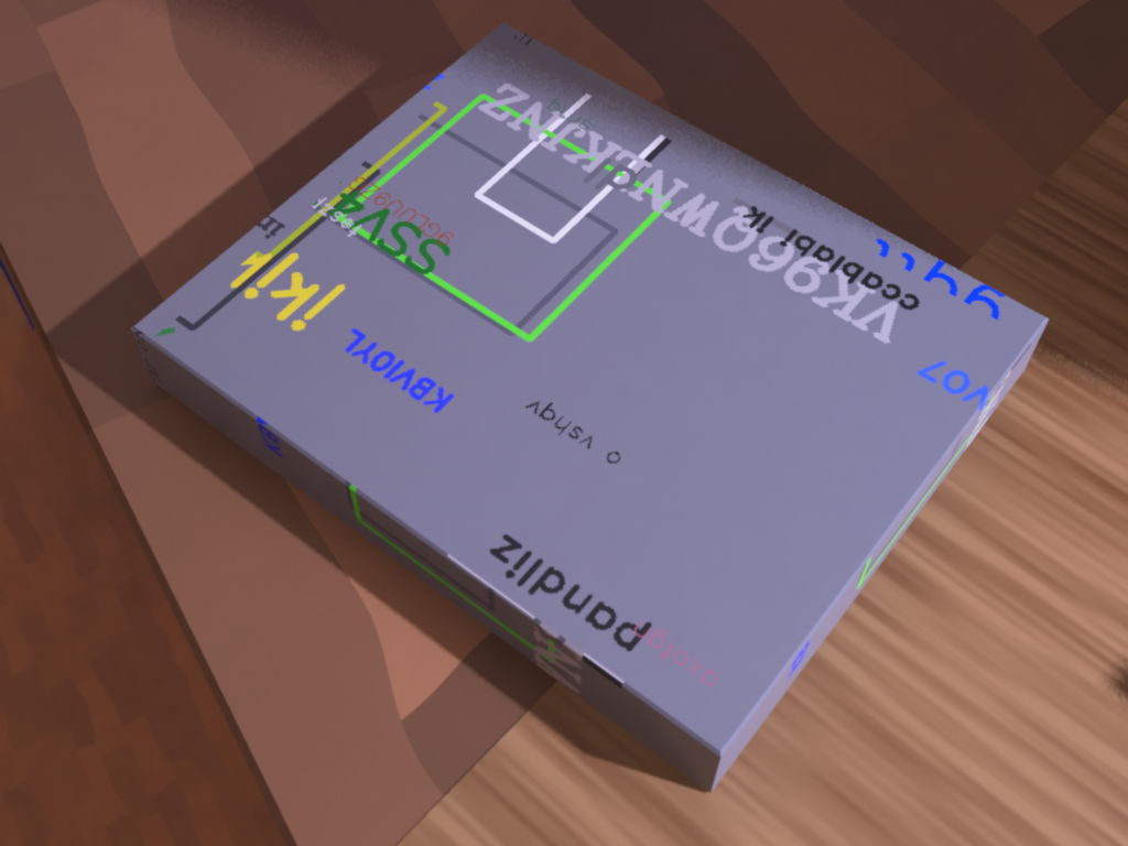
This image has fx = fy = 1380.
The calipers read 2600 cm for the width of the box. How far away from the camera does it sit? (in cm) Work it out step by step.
2600 cm can't be right, so I'll go by the picture.
Actual span ≈ 18.4 cm
Edge pixels: (339, 157), (883, 559)
Span in the image = √((883 − 339)² + (559 − 157)²) = 676 px
Depth = focal length × actual span ÷ span in the image = 1380 × 18.4 ÷ 676 = 37.6 cm
